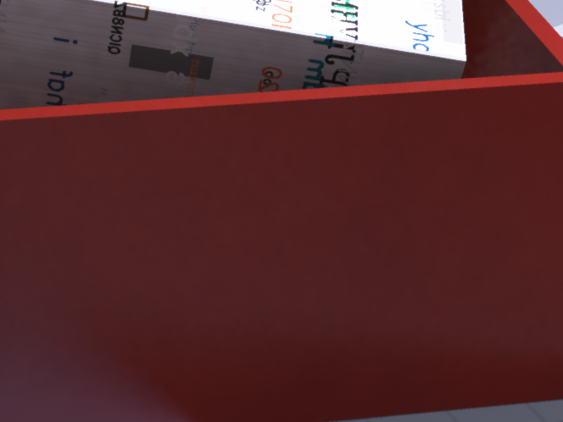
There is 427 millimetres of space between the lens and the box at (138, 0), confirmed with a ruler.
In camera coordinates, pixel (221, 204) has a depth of 423 millimetres.
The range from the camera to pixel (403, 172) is 429 millimetres.
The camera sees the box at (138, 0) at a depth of 427 millimetres.
